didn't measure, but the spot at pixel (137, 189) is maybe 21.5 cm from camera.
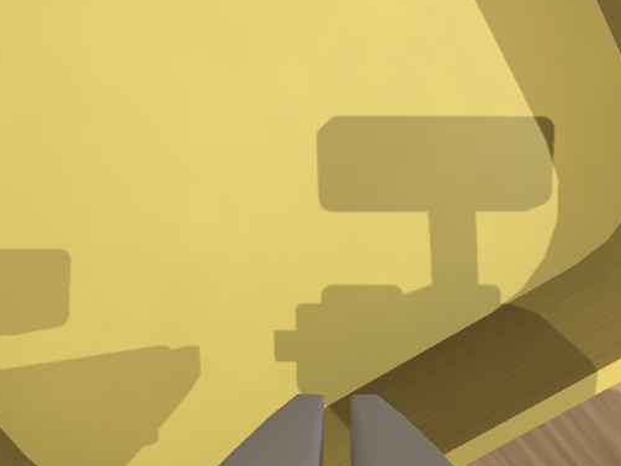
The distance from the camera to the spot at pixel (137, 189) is 18.8 cm.
